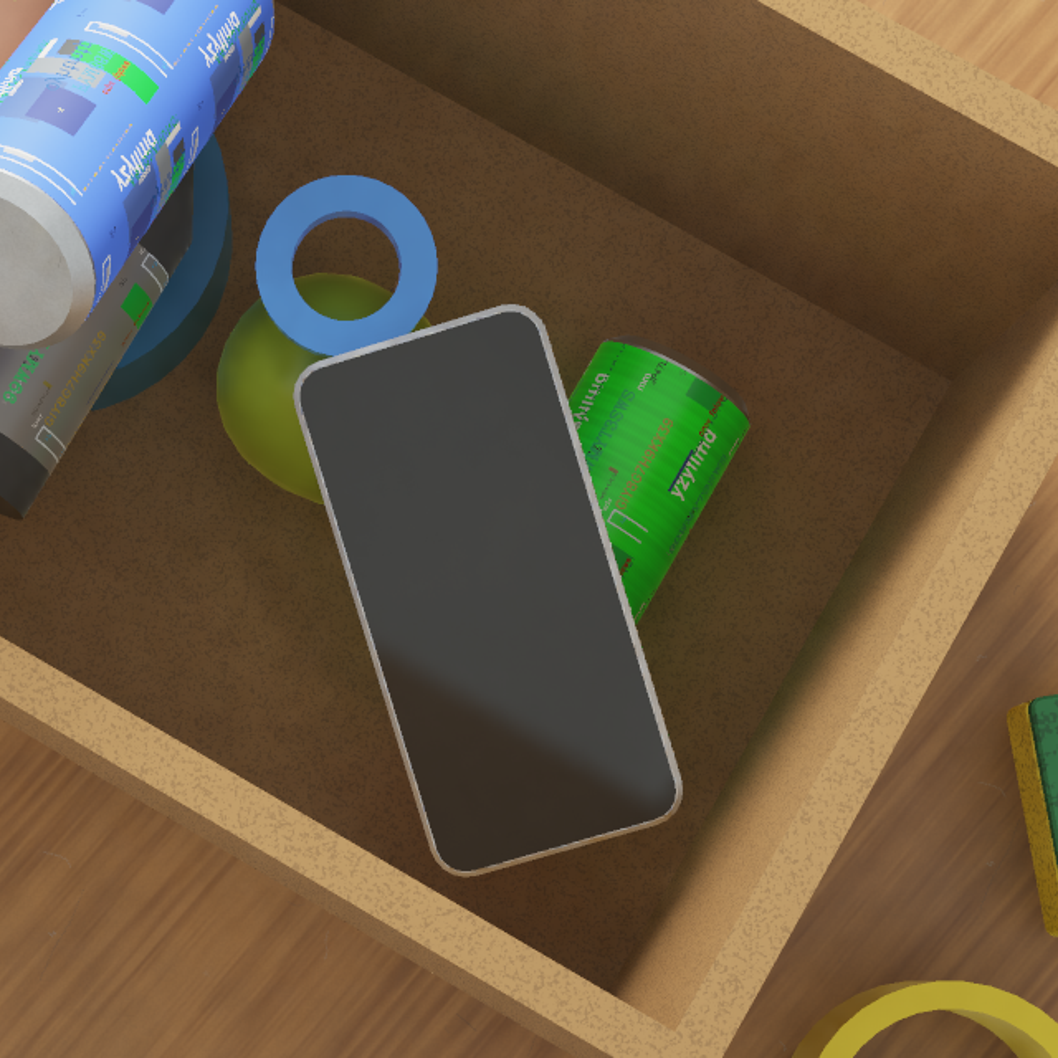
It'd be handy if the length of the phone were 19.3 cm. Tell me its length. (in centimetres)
15.6 cm
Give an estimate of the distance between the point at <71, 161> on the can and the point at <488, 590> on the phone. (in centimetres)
21.4 cm
